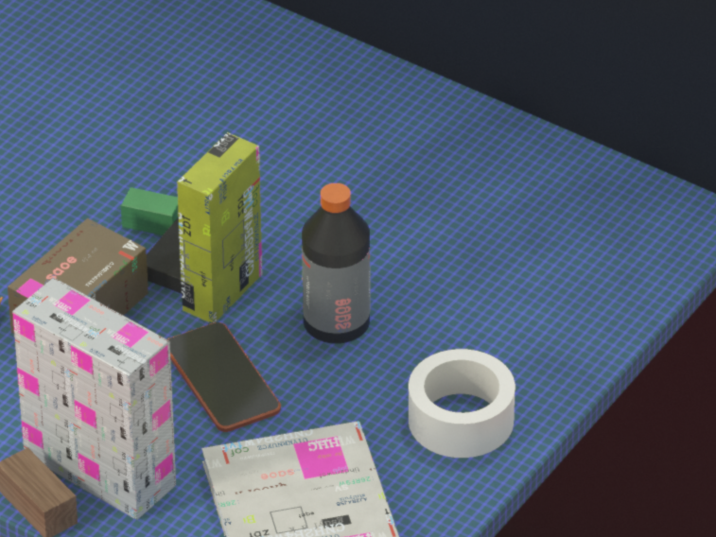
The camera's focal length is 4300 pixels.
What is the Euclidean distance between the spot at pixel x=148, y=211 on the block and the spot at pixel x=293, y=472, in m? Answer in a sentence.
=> The distance is about 0.4 metres.
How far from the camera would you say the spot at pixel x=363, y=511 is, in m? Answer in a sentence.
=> It's roughly 4.21 metres from the lens.
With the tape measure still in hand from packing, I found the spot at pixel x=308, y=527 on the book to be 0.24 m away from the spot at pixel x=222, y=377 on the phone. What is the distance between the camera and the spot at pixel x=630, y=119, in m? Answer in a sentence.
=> It's 4.63 metres away.
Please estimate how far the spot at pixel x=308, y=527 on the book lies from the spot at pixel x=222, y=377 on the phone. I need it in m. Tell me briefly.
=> 0.24 metres
